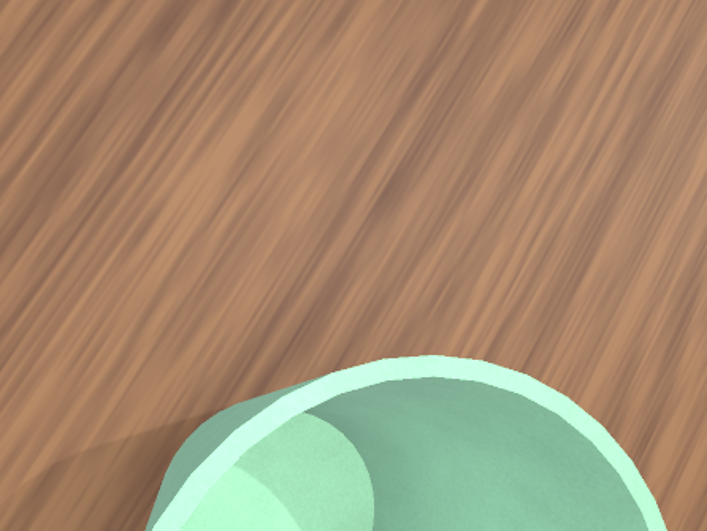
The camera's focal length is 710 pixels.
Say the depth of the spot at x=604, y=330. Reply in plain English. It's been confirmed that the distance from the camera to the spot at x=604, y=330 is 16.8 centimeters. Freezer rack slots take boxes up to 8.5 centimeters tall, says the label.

The z-distance from the camera to the spot at x=604, y=330 is 16.8 centimeters.

